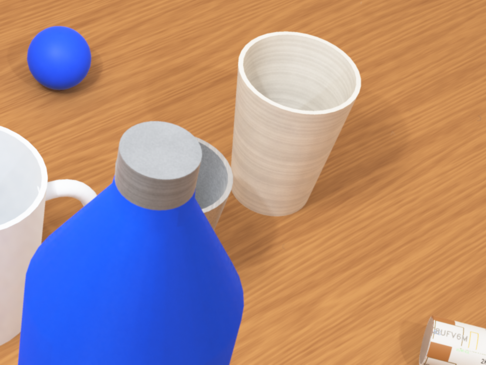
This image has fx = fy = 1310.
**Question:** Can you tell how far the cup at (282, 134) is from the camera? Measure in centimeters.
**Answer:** ~83.2 cm

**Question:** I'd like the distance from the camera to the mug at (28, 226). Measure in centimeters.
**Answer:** ~72.2 cm

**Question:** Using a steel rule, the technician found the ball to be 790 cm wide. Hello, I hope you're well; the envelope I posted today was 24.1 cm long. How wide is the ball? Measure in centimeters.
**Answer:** 790 cm can't be right. It looks like about 4.5 cm.

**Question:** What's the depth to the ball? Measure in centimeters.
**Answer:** ~91.3 cm

